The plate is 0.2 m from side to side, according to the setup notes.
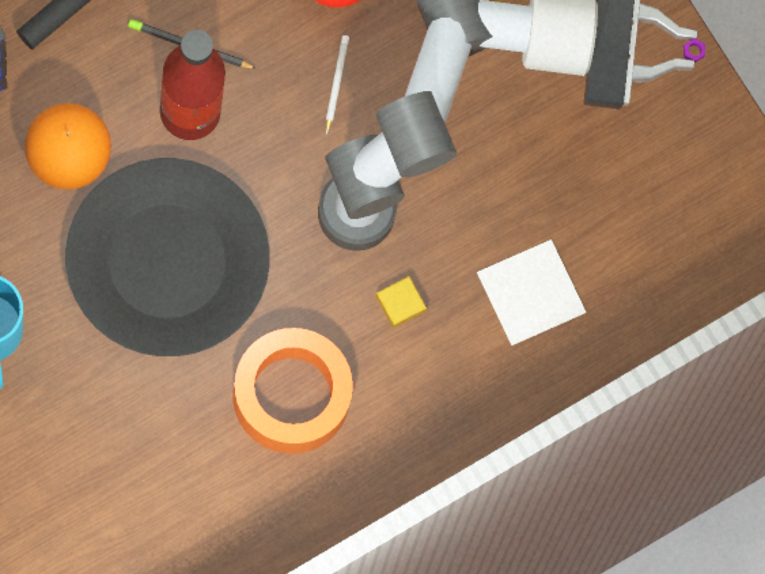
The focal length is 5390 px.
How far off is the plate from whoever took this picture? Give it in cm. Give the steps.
True span ≈ 20.0 cm (your figure)
Edge pixels: (65, 257), (269, 257)
Span in pixels = 269 − 65 = 204 px
Distance from the camera = focal length × true span ÷ span in pixels = 5390 × 20.0 ÷ 204 = 528.4 cm
